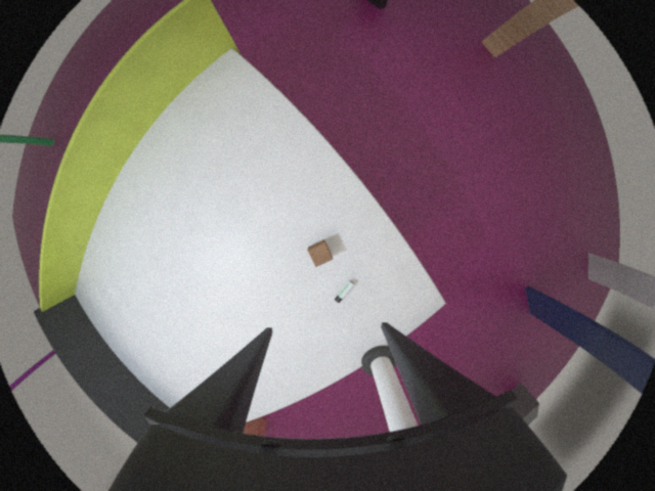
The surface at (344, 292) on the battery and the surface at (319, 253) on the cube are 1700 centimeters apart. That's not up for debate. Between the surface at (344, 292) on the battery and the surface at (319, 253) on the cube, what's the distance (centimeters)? 1700 centimeters can't be right. It looks like about 9.9 centimeters.
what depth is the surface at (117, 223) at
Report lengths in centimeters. 37.8 centimeters
